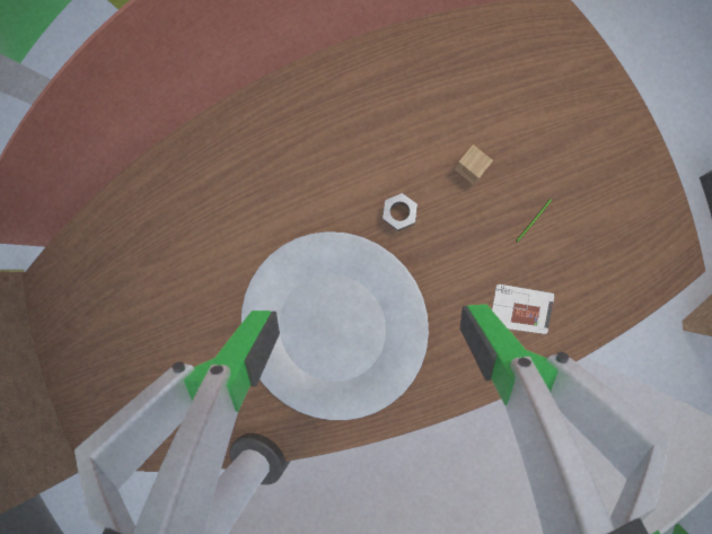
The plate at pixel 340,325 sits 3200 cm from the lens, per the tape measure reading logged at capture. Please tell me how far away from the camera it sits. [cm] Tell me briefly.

It looks closer to 39.2 cm, so I'd double-check that 3200 cm.

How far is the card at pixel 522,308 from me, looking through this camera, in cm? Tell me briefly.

Close to 36.1 cm.

